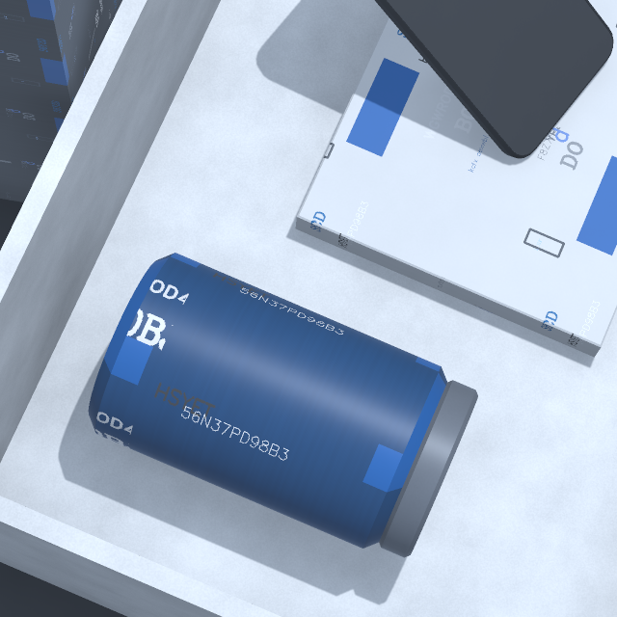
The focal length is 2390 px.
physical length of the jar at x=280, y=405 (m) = 0.151
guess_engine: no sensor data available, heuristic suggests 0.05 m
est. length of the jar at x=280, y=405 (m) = 0.151
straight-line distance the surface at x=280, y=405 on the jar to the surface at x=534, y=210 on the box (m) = 0.169
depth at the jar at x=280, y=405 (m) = 0.999
